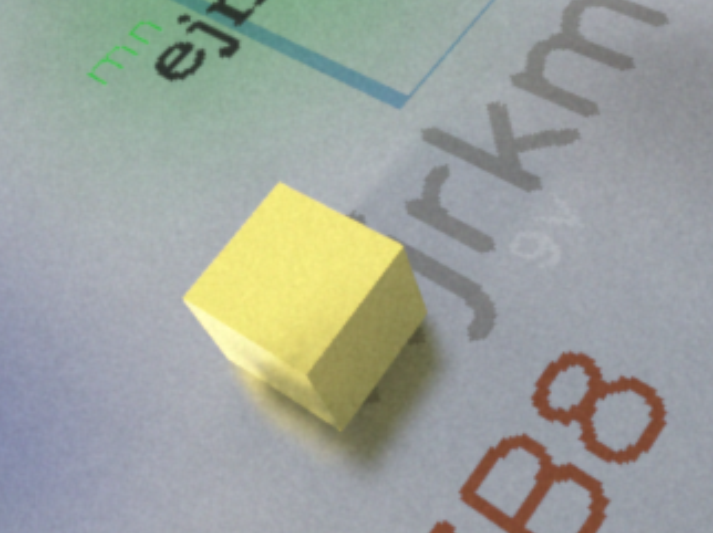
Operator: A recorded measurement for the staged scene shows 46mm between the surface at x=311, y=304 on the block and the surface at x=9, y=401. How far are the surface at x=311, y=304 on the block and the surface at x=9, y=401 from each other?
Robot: I get 46mm.
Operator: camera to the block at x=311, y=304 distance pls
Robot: It's 111mm away.
